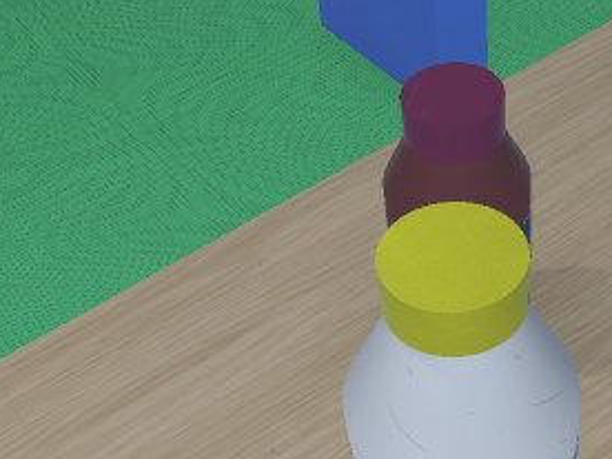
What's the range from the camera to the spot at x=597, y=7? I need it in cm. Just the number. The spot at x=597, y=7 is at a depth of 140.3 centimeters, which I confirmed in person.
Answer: 140.3
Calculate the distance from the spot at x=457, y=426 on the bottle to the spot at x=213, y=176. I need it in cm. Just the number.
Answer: 111.9
